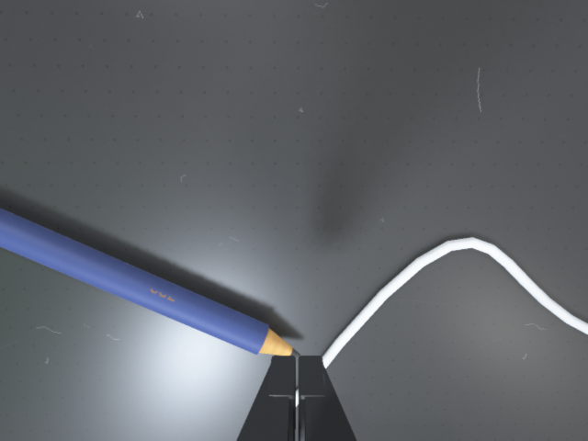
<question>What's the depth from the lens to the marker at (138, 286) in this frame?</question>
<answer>approximately 128 mm</answer>
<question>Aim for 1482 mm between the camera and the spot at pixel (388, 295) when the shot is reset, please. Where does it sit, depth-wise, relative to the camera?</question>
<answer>approximately 139 mm</answer>
